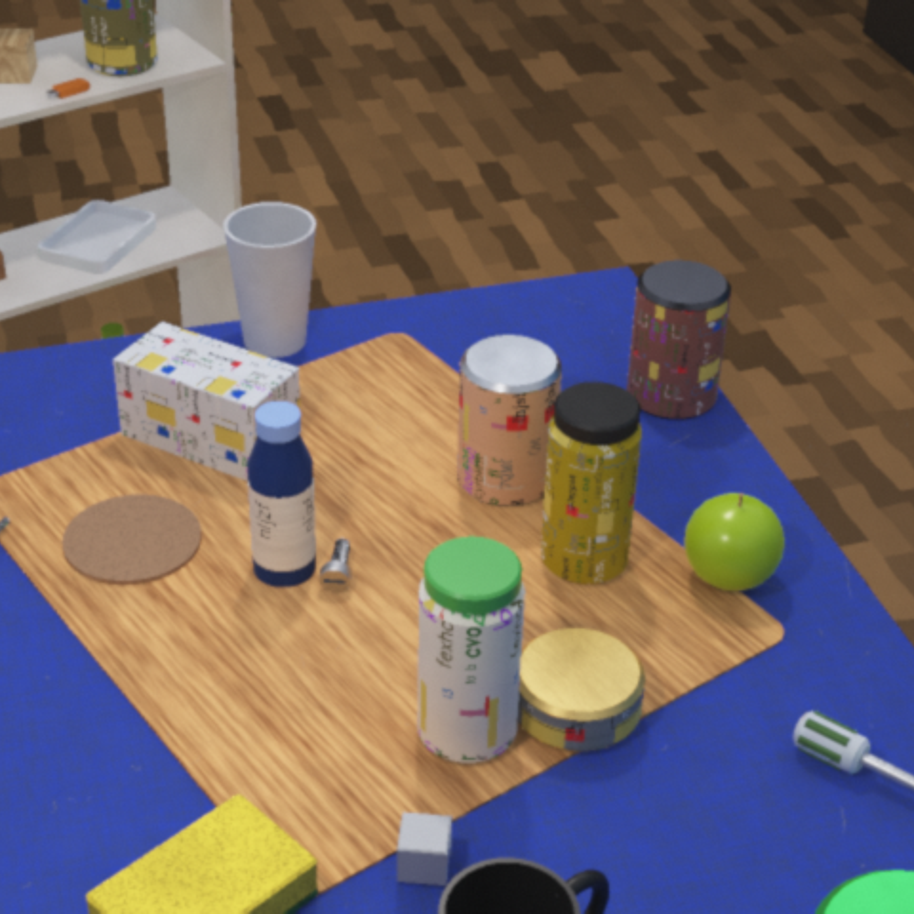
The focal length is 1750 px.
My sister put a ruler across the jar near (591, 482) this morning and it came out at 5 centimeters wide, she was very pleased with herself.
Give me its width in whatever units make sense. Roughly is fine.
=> 5 centimeters
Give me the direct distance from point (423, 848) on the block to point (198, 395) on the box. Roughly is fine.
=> 36 centimeters
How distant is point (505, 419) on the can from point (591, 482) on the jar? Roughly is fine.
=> 9 centimeters
